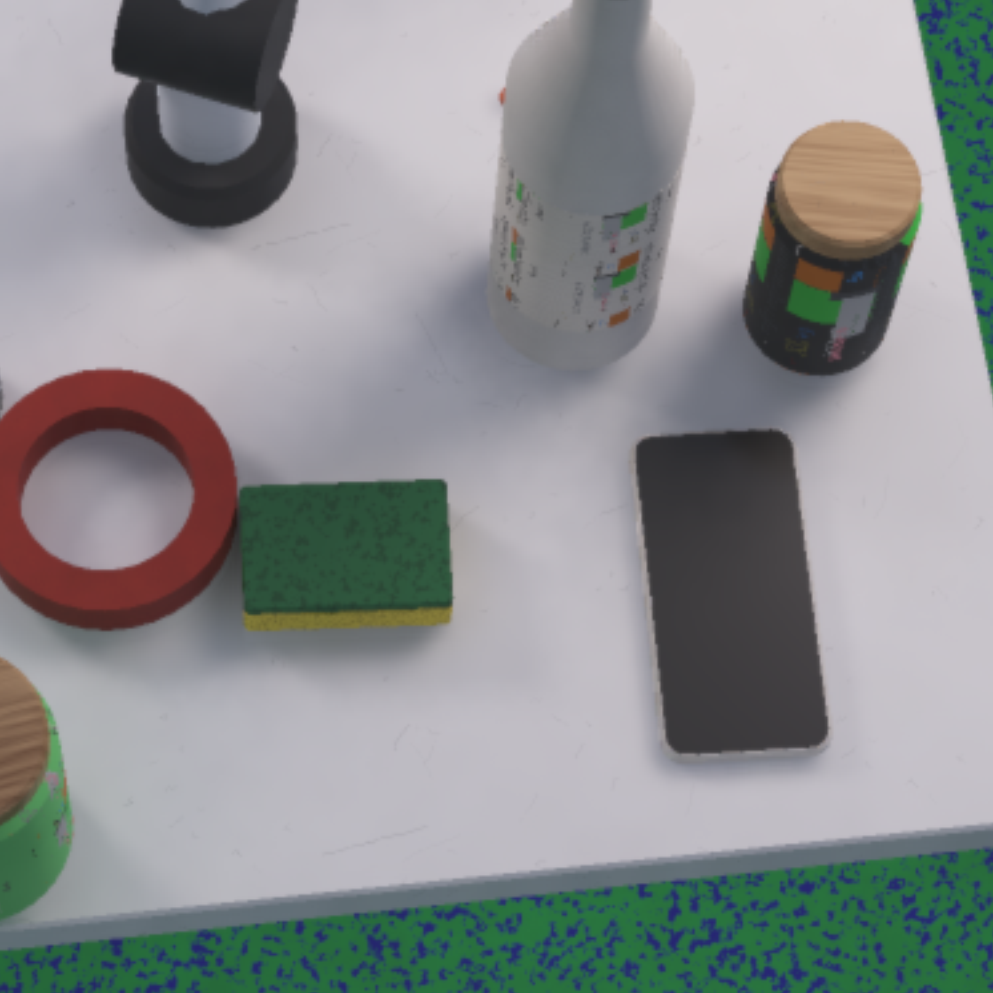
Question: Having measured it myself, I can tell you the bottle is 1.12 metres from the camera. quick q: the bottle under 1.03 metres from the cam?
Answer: no

